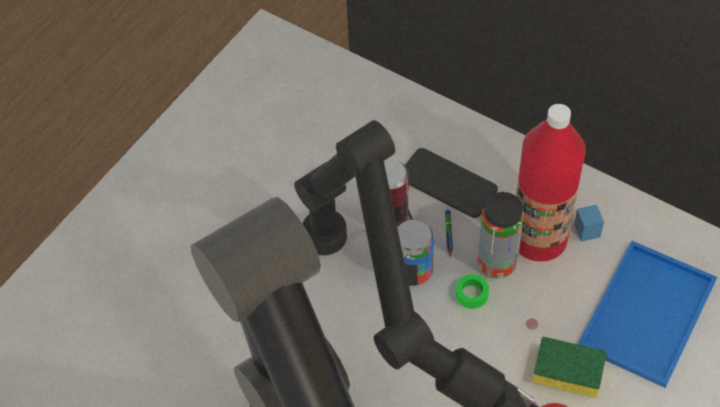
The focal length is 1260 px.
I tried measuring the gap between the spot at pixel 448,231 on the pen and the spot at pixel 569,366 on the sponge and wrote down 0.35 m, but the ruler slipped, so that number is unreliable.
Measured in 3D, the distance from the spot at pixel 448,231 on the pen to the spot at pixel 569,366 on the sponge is 0.3 m.
